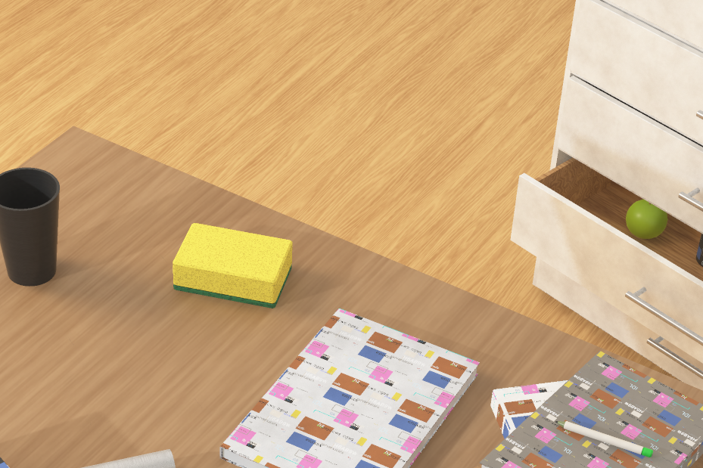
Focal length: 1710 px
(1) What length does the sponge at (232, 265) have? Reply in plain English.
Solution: close to 12 cm
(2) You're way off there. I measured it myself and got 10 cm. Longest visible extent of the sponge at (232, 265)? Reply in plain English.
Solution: It's 10 cm, as stated.
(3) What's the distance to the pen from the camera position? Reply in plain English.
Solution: 124 cm.
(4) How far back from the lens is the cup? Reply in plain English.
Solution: 147 cm.
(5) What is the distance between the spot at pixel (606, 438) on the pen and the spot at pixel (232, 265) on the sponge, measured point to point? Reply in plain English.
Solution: 40 cm
